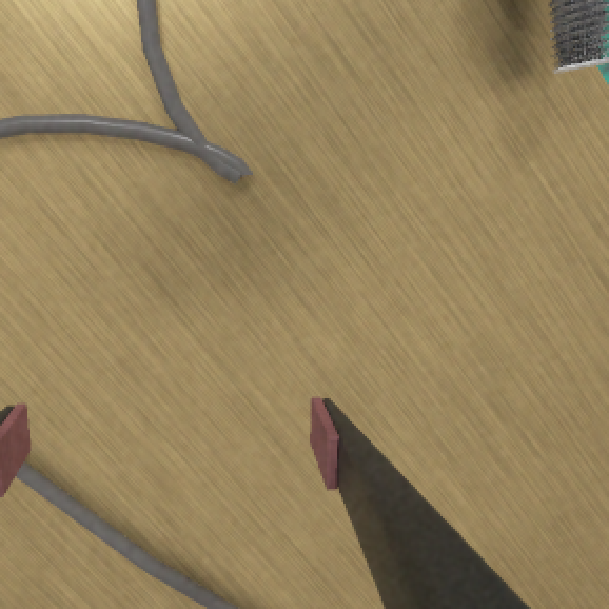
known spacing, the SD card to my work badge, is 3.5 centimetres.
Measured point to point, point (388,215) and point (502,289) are 5 centimetres apart.
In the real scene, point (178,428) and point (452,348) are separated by 11 centimetres, point to point.
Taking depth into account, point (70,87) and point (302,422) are 15 centimetres apart.
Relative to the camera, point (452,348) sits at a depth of 22 centimetres.
